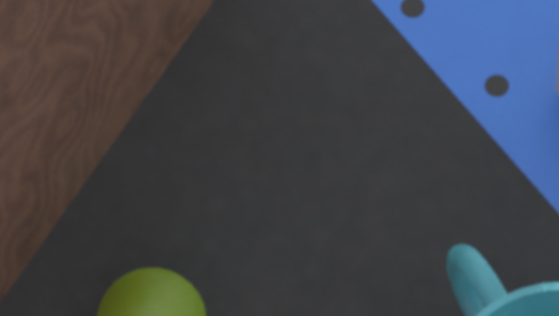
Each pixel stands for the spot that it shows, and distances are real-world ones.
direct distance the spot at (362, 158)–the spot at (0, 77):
19.6 centimeters
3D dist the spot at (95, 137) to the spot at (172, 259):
5.8 centimeters
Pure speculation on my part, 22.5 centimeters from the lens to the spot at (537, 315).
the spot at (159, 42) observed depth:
122.7 centimeters
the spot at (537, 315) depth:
114.1 centimeters
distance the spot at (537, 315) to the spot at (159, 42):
20 centimeters
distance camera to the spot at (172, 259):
121.5 centimeters
